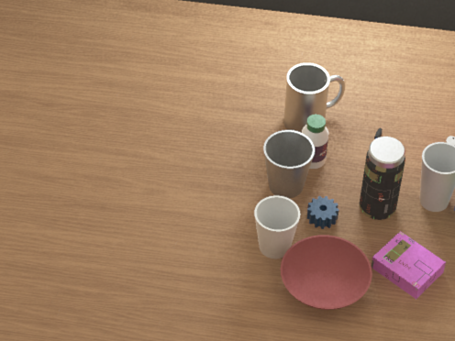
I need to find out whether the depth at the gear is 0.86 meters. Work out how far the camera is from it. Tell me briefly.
Roughly 2.12 meters.
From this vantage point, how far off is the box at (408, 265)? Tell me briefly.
It's 2.05 meters away.
